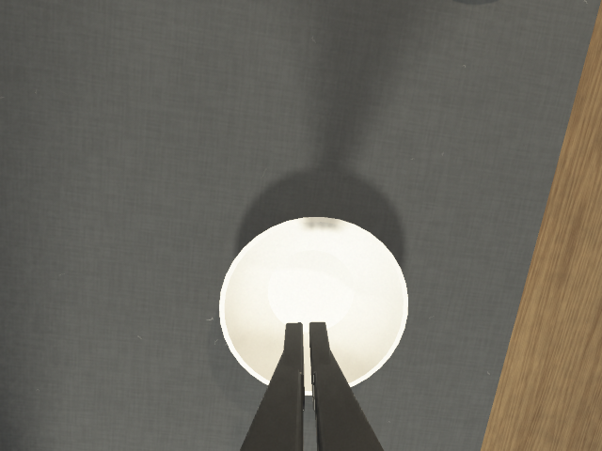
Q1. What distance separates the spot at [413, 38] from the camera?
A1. Somewhere near 0.194 m.

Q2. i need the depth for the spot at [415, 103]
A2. 0.201 m.

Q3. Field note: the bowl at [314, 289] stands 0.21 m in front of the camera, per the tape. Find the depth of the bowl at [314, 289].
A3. The stated value is 0.21 m.

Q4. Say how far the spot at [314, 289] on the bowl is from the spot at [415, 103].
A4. It comes to 0.14 m.

